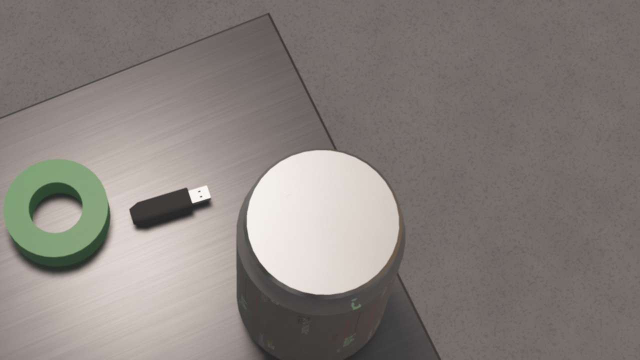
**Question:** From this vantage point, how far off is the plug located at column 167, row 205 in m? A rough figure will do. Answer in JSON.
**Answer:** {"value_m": 0.9}

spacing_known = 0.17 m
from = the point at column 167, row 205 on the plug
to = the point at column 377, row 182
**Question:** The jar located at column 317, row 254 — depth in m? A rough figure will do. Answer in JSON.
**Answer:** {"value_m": 0.75}

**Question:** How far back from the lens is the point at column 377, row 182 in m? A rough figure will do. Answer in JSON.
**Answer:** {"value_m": 0.76}

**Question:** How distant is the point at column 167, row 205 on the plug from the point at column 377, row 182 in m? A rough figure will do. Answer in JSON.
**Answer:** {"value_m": 0.17}

